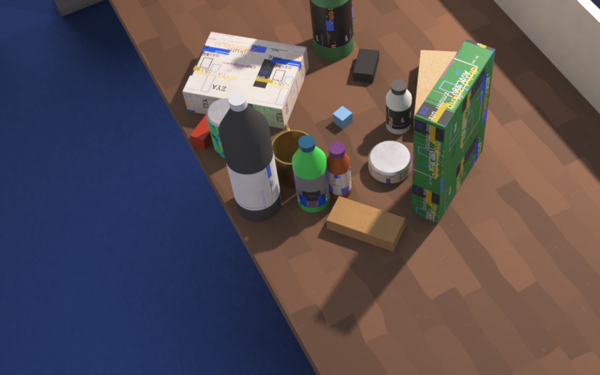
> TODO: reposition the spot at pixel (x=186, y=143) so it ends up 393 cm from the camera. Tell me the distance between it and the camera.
It's 310 cm away.
